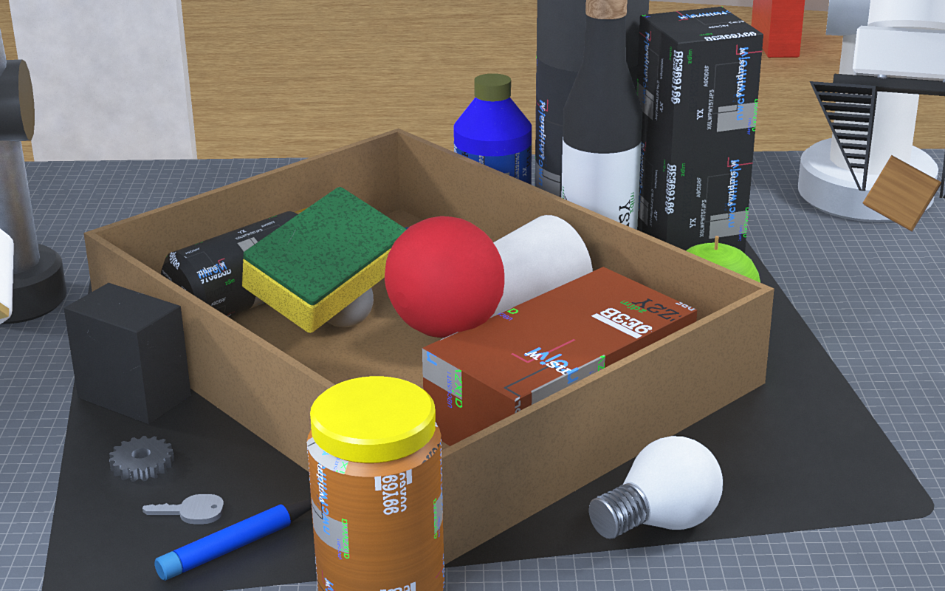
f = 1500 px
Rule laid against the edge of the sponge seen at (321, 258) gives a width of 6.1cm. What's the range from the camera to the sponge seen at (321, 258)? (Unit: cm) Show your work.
Physical span ≈ 6.1 cm (given)
Edge pixels: (294, 218), (356, 299)
Apparent span = √((356 − 294)² + (299 − 218)²) = 102 px
Depth = focal length × physical span / apparent span = 1500 × 6.1 / 102 = 89.7 cm
